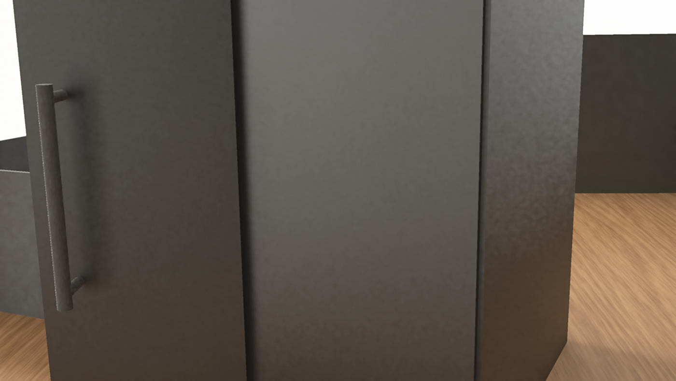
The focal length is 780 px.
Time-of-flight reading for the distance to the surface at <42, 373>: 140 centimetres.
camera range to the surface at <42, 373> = 140 centimetres
